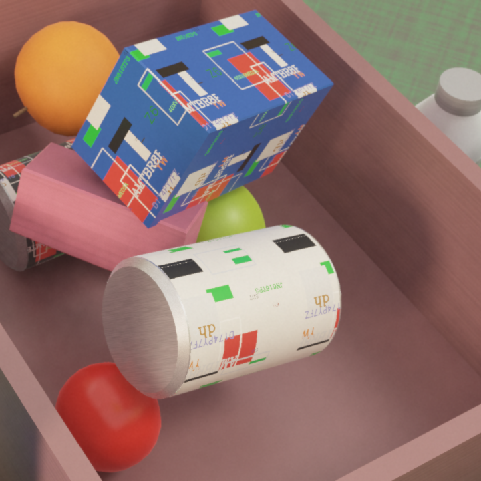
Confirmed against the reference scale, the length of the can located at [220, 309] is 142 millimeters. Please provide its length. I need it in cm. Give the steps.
True span ~ 14.2 cm, as given
There's nothing to calculate: the length is 14.2 cm.
